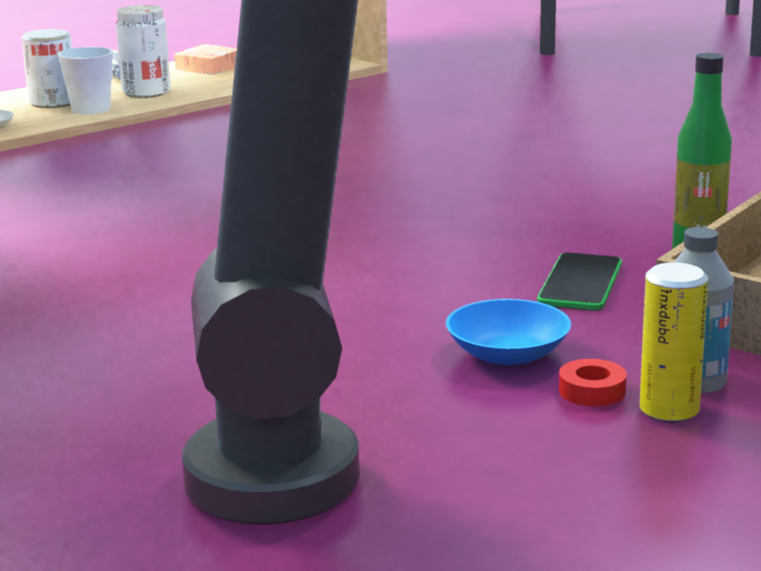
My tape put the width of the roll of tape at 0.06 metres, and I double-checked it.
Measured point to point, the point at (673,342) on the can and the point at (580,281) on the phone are 0.33 metres apart.
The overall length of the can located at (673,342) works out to 0.14 metres.
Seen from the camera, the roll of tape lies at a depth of 1.3 metres.
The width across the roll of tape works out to 0.06 metres.
